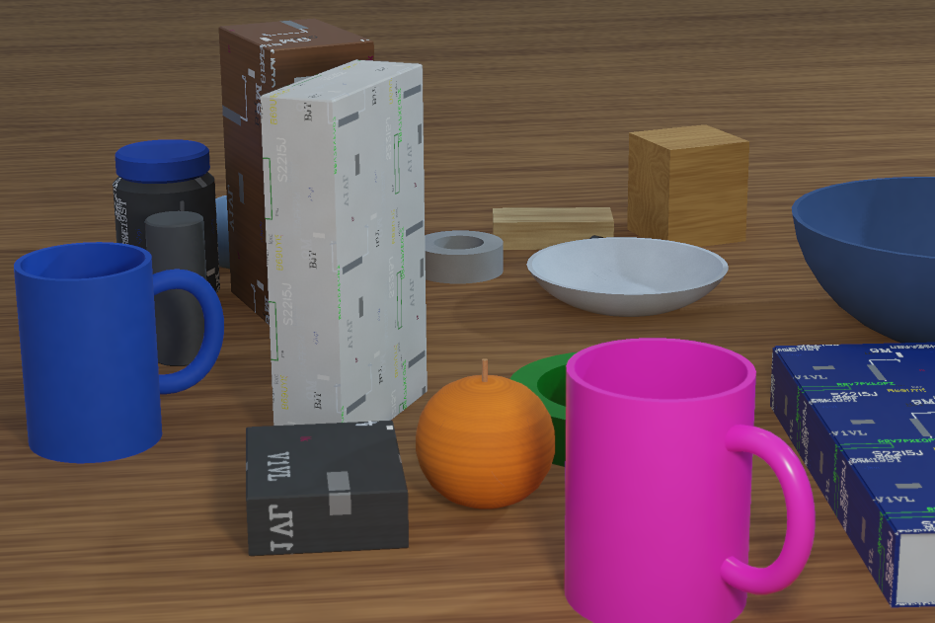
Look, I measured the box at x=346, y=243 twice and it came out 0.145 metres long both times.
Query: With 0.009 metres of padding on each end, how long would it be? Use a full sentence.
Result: Going by the figure you gave, it's 0.163 metres.
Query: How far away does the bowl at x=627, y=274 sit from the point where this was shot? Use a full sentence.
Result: The depth of the bowl at x=627, y=274 is 0.936 metres.
